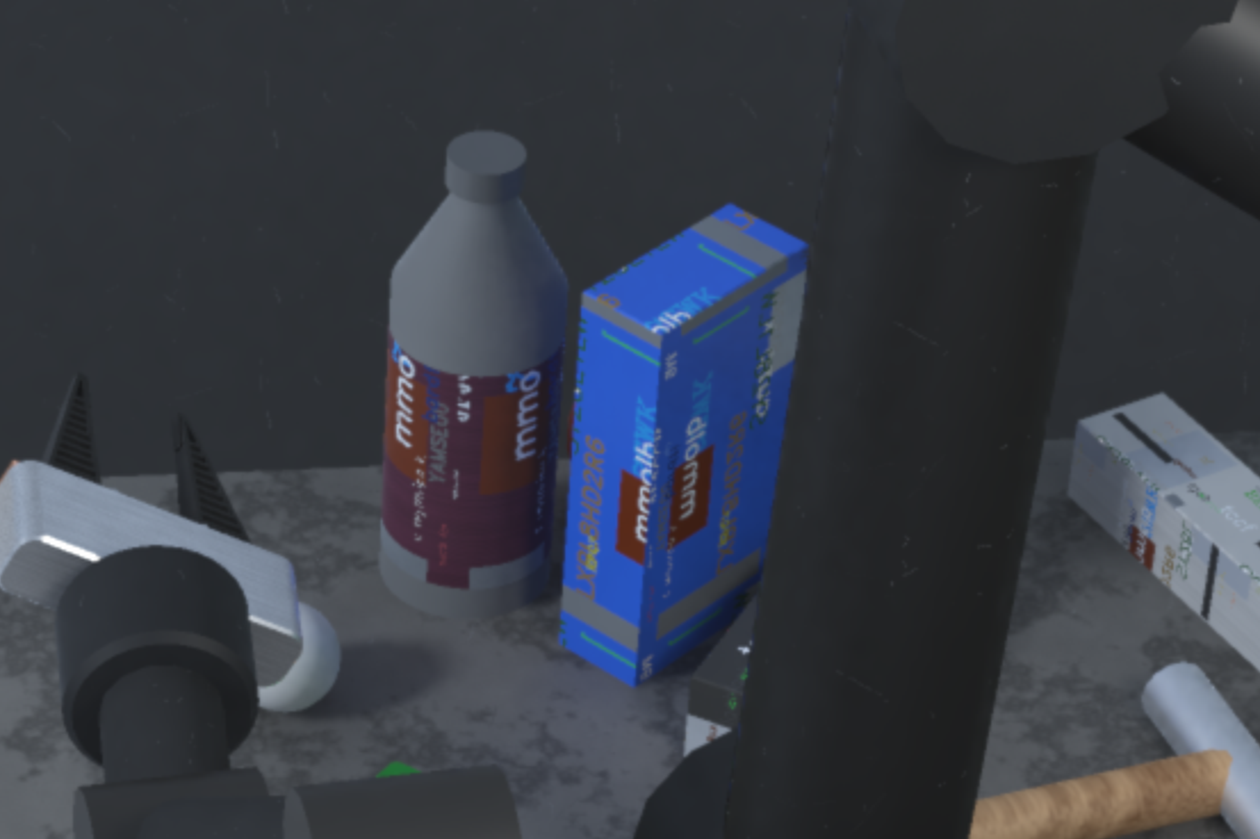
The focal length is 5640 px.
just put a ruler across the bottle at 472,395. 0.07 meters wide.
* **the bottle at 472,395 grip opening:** 0.07 meters
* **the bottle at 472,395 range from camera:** 2.27 meters
